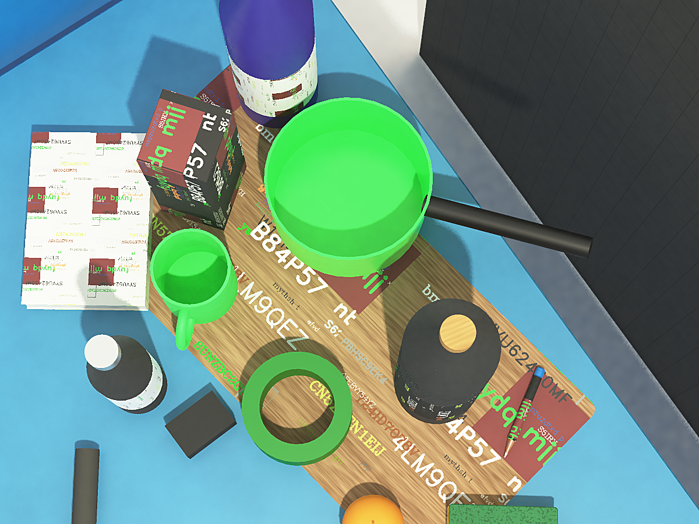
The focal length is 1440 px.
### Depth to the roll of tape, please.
146 cm

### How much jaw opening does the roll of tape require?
11 cm

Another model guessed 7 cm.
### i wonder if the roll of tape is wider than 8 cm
yes

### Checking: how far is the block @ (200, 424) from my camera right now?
147 cm

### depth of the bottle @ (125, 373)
133 cm

